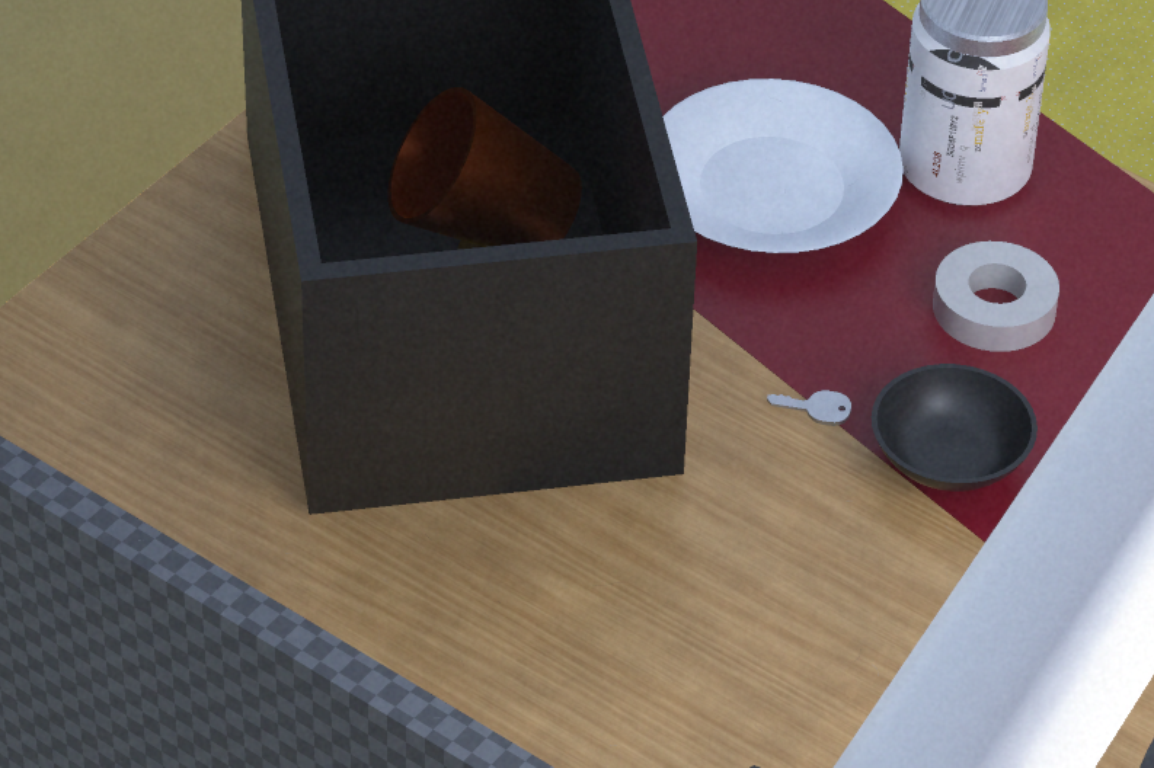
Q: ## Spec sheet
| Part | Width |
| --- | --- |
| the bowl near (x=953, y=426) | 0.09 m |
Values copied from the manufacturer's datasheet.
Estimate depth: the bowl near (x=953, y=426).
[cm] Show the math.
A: Physical span = 9.0 cm (from the question)
Edge pixels: (873, 427), (1036, 427)
Apparent span = 1036 - 873 = 163 px
Focal length: about 4070 px
Distance from the camera = focal length * physical span / apparent span = 4070 * 9.0 / 163 = 224.7 cm
